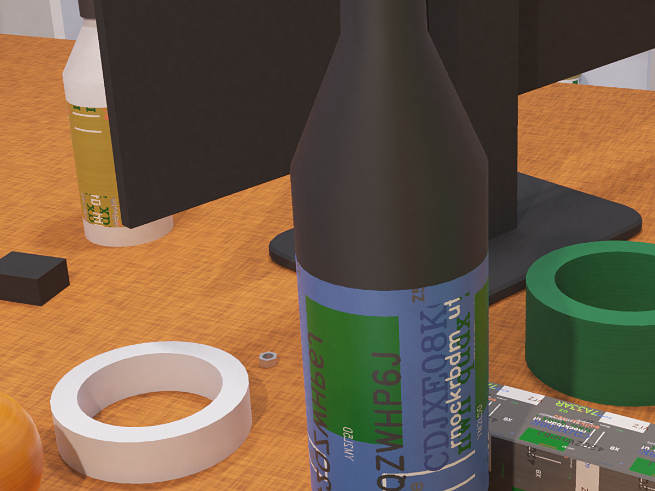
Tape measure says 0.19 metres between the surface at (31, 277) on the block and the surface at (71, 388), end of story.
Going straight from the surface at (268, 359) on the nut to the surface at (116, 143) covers 0.18 metres.
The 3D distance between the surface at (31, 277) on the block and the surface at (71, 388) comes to 0.19 metres.
